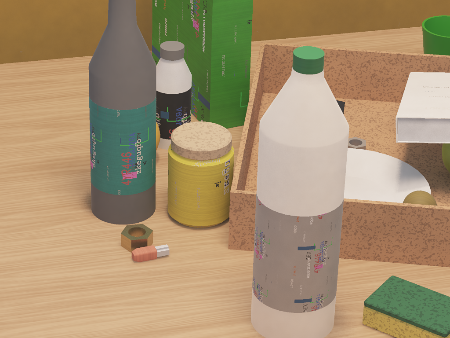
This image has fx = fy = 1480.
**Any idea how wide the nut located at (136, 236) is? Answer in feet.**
Around 0.1 ft

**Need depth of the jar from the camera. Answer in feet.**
Around 5.5 ft

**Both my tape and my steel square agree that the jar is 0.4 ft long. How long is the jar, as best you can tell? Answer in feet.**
0.4 ft

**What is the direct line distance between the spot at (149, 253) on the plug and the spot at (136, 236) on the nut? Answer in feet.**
Around 0.1 ft

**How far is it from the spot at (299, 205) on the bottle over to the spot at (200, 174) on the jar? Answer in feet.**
Around 0.8 ft

